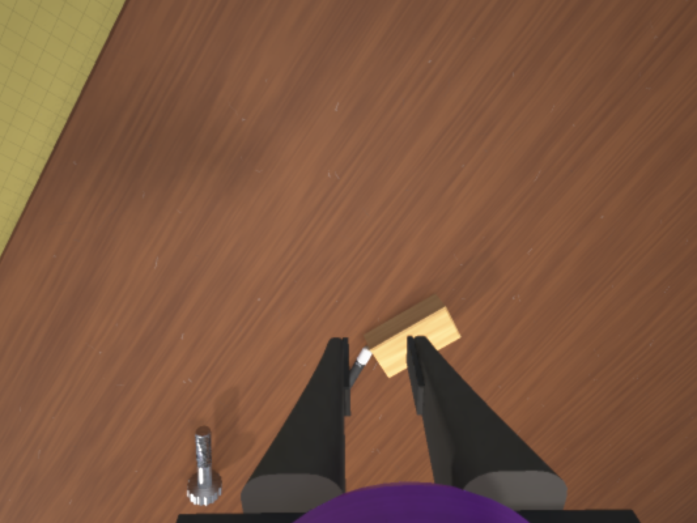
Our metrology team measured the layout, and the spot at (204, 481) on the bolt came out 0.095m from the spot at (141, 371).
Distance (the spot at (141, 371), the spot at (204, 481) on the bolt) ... 0.095m
